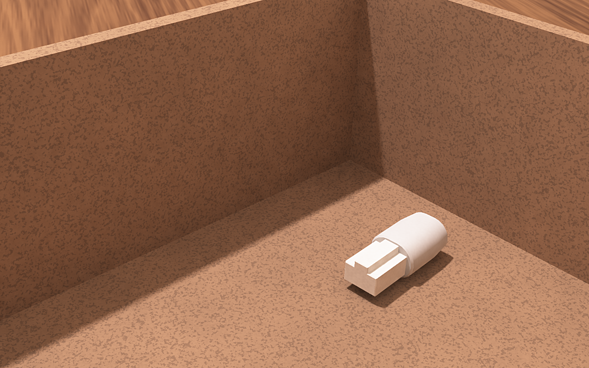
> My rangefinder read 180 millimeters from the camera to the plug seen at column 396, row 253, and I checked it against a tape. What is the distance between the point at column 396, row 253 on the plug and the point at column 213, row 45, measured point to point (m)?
0.064
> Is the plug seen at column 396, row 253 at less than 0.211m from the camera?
Yes.
